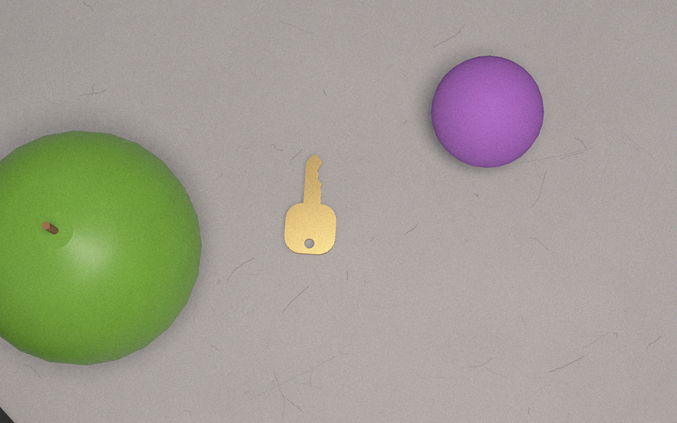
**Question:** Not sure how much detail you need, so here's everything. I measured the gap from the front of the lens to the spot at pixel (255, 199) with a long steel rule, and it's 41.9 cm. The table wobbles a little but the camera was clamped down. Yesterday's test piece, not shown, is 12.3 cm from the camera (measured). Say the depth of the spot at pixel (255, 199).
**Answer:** Depth: 41.9 cm.

